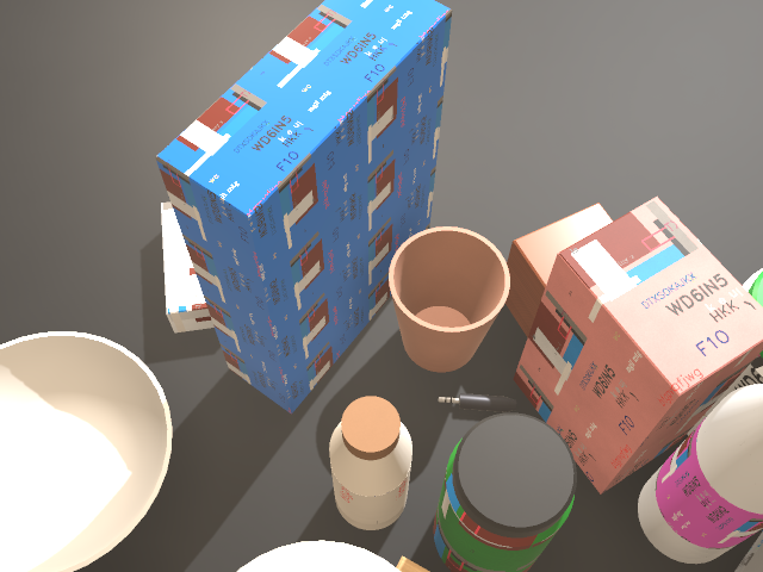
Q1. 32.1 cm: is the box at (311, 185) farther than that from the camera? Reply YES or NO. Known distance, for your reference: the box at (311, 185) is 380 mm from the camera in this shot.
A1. YES

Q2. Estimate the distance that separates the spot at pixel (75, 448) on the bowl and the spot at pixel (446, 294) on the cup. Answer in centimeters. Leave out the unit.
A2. 24

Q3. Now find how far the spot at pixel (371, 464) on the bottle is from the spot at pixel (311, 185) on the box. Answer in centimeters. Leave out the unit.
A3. 13.5

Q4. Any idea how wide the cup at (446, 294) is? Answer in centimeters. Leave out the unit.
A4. 6.5

